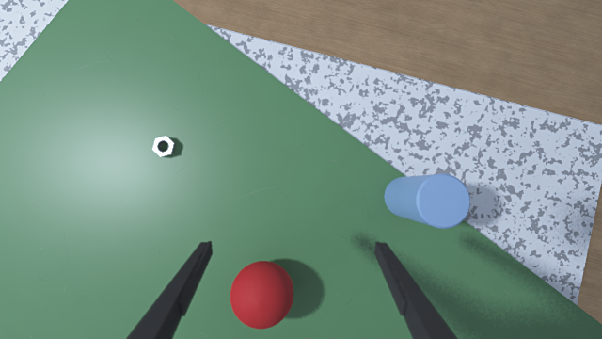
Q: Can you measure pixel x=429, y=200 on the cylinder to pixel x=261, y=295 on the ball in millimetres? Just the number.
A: 106
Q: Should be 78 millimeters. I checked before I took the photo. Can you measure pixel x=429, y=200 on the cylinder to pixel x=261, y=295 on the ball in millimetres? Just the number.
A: 78
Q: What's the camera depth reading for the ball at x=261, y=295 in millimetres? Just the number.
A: 127
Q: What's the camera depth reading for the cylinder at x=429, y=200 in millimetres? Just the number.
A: 114
